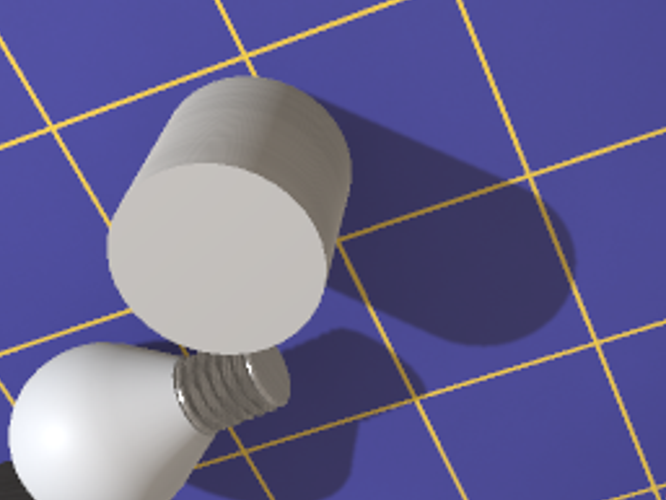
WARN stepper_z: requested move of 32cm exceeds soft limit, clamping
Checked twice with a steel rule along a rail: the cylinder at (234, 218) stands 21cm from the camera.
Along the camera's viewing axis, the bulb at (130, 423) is 24cm out.
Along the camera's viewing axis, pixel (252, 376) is 24cm out.
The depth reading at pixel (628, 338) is 25cm.
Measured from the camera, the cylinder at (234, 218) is 21cm away.
